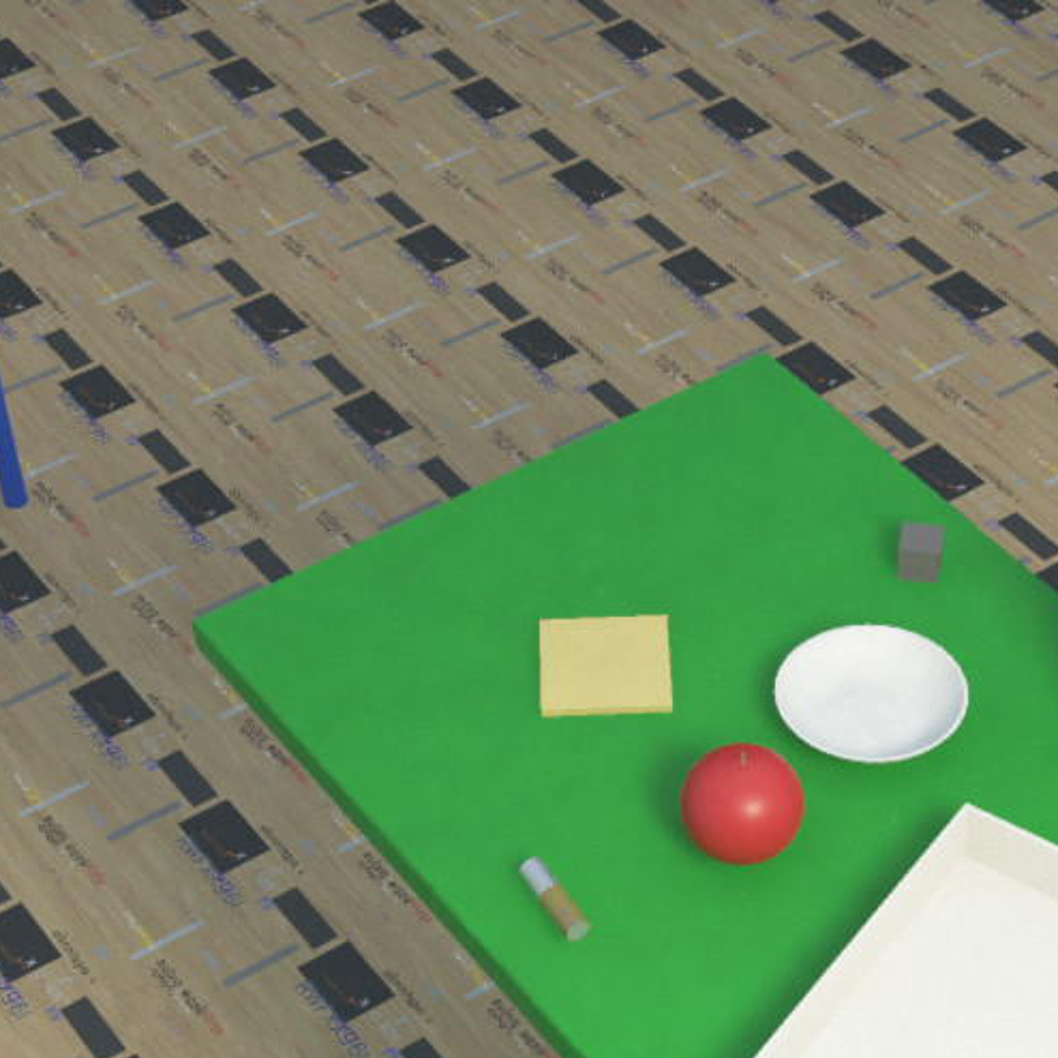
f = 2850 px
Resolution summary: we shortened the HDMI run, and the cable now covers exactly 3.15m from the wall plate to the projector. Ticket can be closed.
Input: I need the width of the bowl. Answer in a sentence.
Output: The bowl has a width of 0.13m.
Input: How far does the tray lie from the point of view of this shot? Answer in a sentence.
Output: Relative to the camera, the tray sits at a depth of 1.81m.
